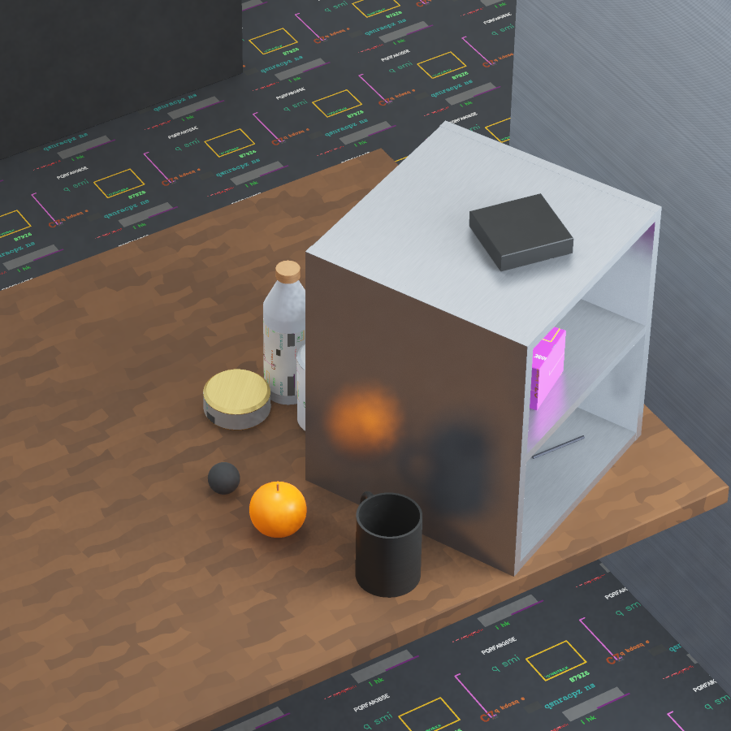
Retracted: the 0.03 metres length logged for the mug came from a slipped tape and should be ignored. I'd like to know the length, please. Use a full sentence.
The overall length of the mug works out to 0.12 metres.
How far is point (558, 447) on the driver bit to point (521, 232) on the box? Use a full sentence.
In the real scene, point (558, 447) on the driver bit and point (521, 232) on the box are separated by 0.38 metres, point to point.
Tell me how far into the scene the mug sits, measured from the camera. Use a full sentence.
Seen from the camera, the mug lies at a depth of 3.9 metres.
